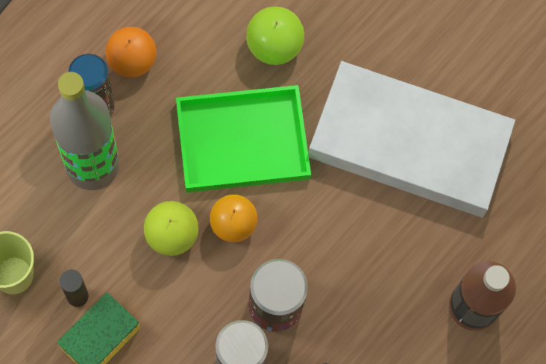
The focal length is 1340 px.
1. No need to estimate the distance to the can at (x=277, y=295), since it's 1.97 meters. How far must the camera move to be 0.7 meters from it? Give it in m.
1.27 meters
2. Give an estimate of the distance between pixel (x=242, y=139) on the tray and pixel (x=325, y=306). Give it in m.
0.31 meters
